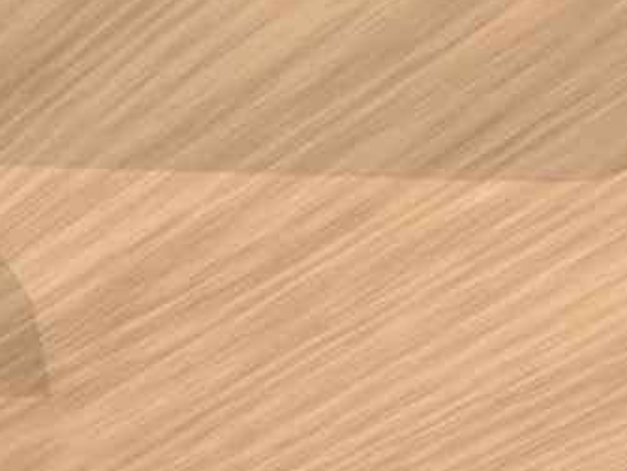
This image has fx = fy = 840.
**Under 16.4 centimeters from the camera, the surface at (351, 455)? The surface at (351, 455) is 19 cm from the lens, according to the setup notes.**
No.

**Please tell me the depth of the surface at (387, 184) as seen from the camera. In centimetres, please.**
15.6 centimeters.

